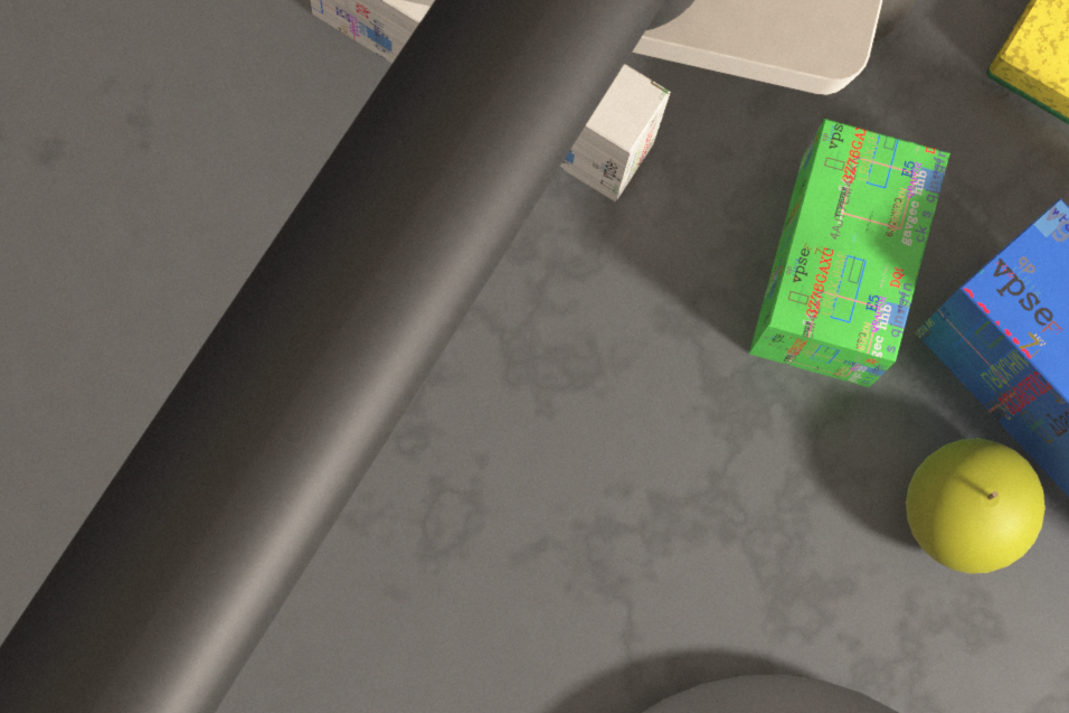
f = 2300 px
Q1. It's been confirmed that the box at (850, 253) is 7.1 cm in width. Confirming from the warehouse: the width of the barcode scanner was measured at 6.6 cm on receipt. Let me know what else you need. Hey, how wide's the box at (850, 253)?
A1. 7.1 cm.

